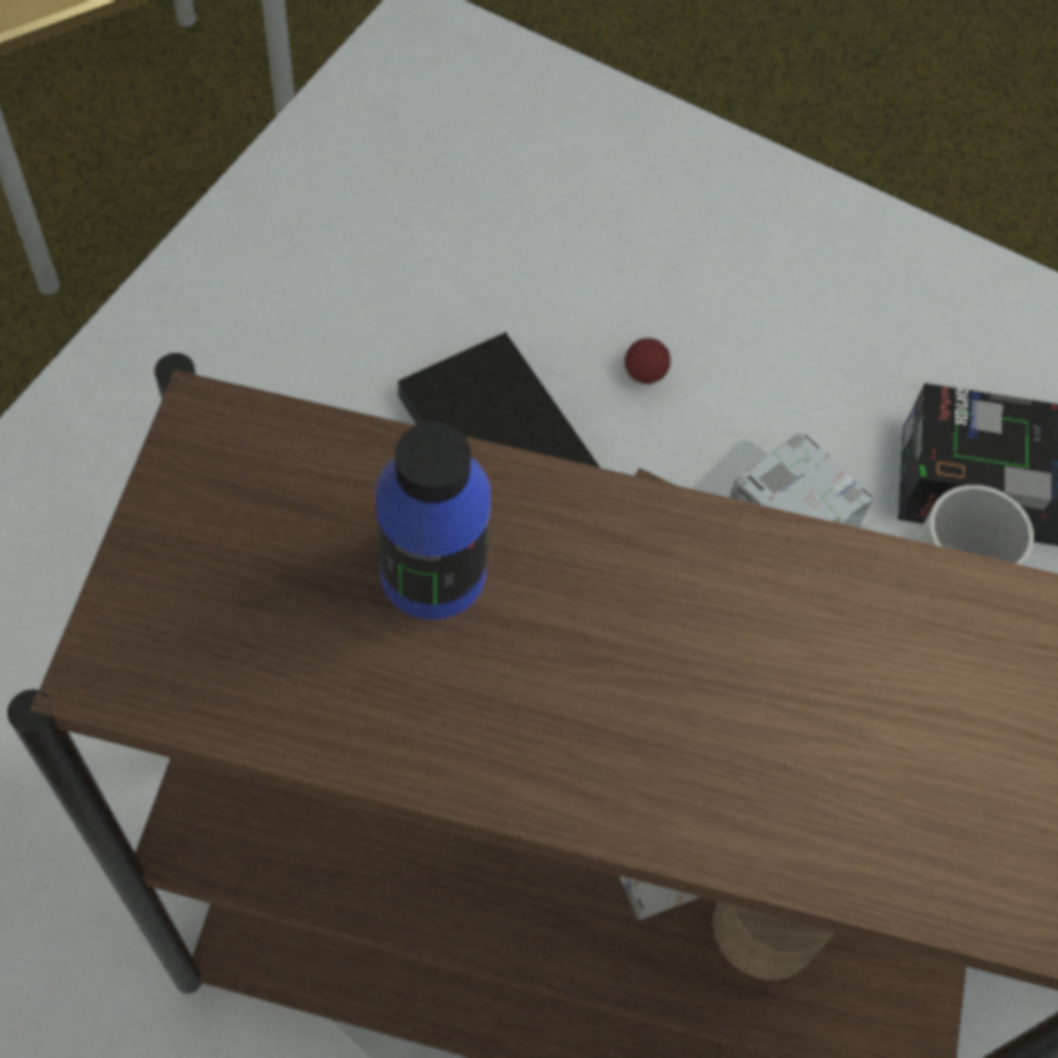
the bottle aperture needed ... 0.044 m
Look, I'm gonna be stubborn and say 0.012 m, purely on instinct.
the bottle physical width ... 0.044 m
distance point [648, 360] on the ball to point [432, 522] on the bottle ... 0.732 m
